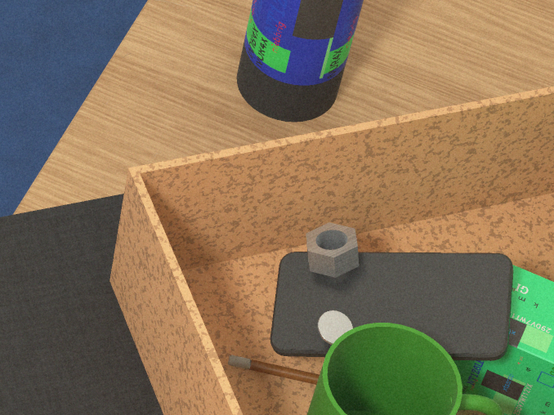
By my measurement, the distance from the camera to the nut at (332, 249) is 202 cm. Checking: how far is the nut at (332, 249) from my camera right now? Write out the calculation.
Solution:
Depth = 202.0 cm (as stated)
So the depth is 202.0 cm.
